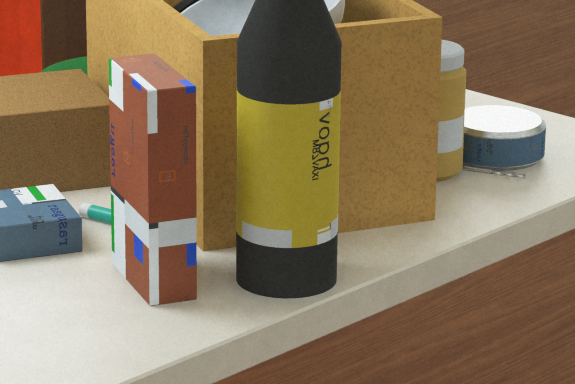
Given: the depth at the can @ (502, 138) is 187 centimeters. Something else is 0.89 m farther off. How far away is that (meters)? 2.76 m
